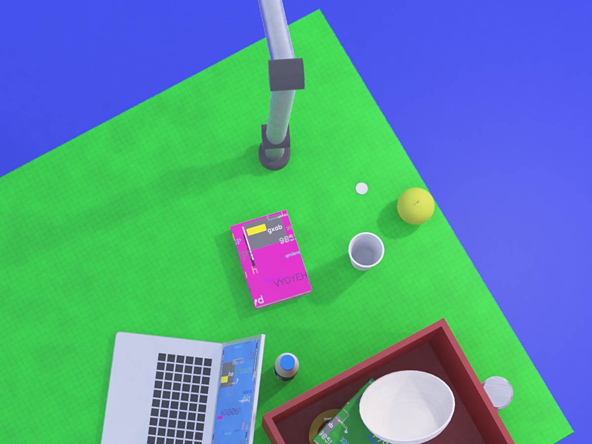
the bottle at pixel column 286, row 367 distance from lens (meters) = 3.01
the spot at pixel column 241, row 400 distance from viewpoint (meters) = 2.99
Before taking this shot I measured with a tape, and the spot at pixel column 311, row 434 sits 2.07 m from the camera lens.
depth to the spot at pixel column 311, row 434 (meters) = 2.07
